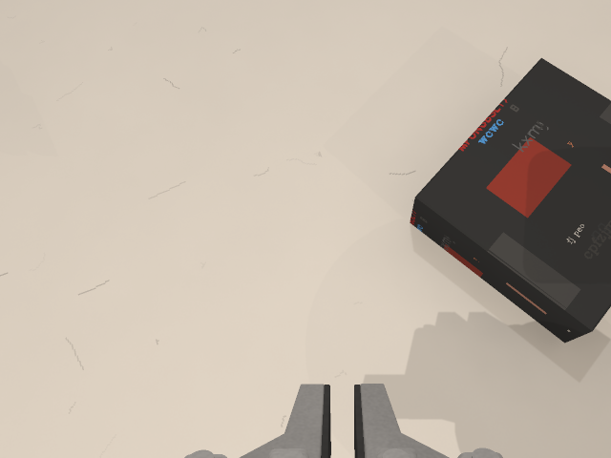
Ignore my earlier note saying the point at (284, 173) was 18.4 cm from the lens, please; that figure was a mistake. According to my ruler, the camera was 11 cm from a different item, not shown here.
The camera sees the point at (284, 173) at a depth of 25.4 cm.
